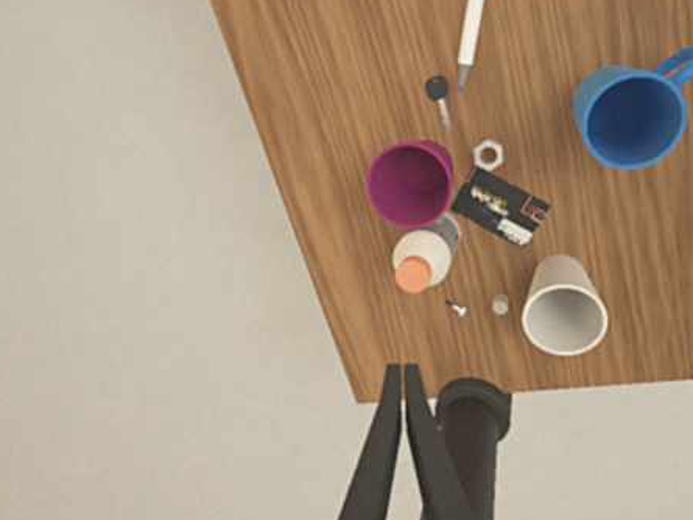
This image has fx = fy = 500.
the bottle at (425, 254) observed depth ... 17 in
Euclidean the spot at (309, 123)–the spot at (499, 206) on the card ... 8 in
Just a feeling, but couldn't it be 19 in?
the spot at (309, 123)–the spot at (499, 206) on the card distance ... 8 in
